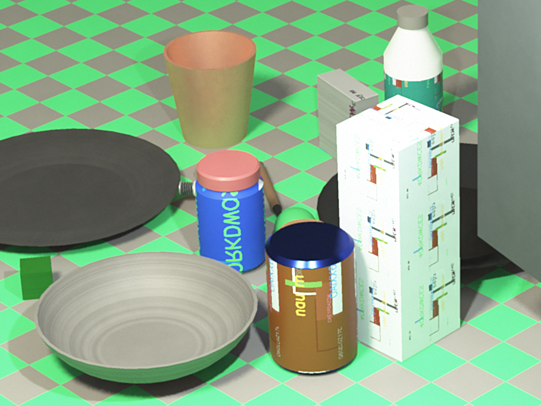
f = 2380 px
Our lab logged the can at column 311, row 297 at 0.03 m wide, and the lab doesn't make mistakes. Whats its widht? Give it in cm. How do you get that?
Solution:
Physical span ≈ 3.0 cm (as stated)
No estimate is needed, so the answer is 3.0 cm.
